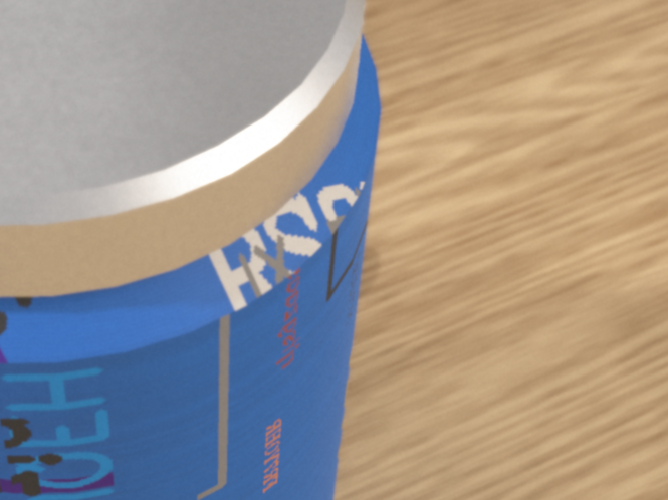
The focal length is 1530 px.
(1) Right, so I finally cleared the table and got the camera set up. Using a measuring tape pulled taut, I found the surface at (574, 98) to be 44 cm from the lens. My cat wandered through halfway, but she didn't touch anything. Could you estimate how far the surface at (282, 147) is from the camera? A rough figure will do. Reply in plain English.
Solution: The depth is 19 cm.
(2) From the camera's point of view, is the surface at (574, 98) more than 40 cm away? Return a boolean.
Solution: true
